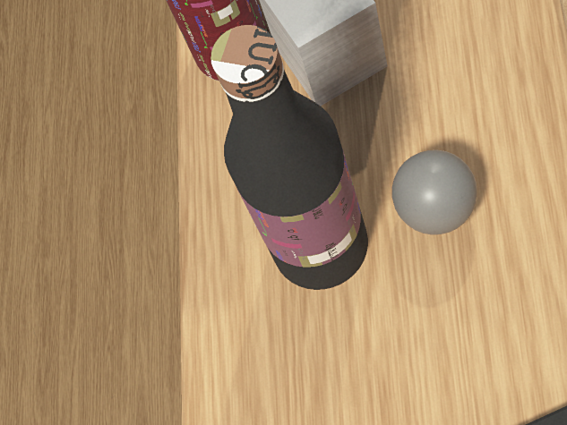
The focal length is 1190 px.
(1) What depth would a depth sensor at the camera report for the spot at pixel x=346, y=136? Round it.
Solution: 76 centimetres
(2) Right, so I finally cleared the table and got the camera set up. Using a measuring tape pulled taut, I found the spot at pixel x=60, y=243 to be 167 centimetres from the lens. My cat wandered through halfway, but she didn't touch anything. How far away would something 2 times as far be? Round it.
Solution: 334 centimetres
